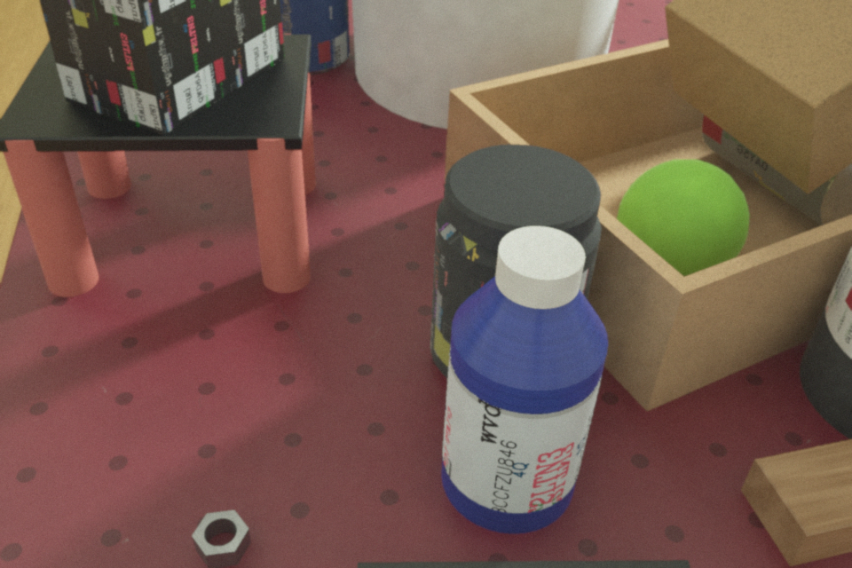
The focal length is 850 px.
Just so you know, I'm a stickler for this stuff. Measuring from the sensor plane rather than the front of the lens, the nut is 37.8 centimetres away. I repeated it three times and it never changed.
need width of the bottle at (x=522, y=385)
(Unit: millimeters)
60 millimetres wide.
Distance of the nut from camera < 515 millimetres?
Yes.
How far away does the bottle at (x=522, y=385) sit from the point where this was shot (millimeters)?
The depth is 324 millimetres.
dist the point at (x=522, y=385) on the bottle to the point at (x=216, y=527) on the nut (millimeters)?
Straight line: 156 millimetres.
